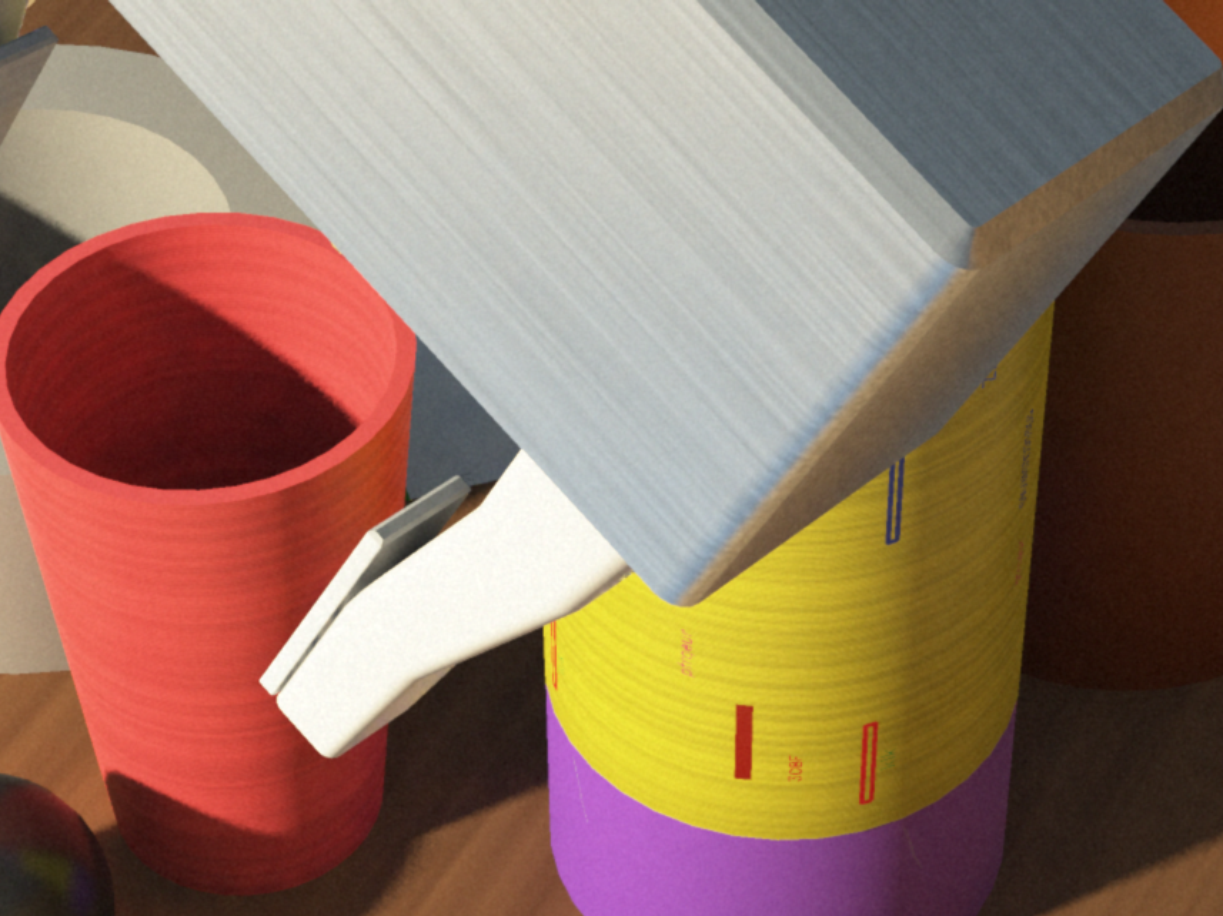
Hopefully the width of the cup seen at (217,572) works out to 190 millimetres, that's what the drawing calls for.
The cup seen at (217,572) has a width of 57 millimetres.
